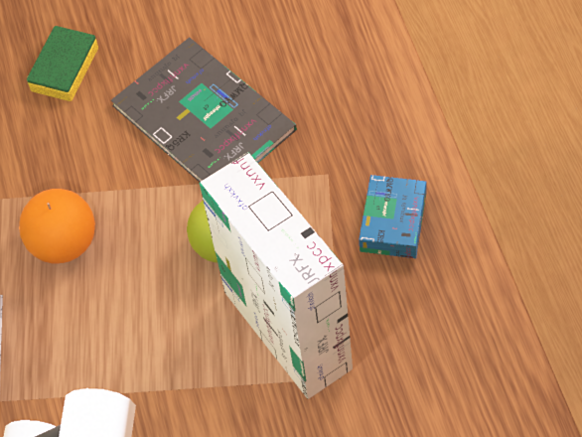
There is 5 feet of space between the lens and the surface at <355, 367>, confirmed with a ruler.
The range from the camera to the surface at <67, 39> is 6 feet.
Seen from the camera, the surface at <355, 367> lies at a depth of 5 feet.
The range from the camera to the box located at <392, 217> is 5 feet.
